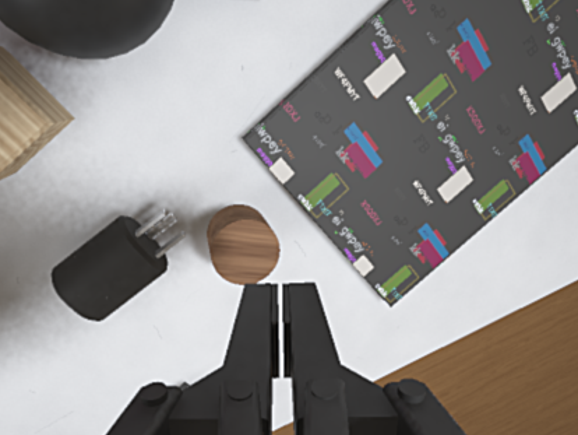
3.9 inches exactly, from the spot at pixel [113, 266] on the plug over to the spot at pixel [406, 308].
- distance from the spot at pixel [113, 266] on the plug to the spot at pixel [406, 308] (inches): 3.9
